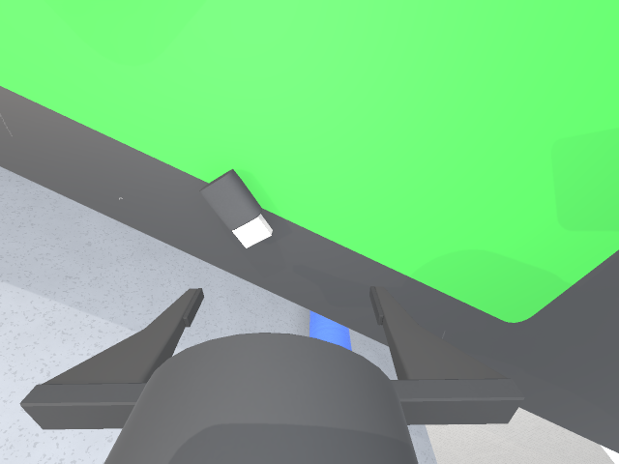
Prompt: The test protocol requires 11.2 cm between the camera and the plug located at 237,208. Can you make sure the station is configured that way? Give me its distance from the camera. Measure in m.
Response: 0.131

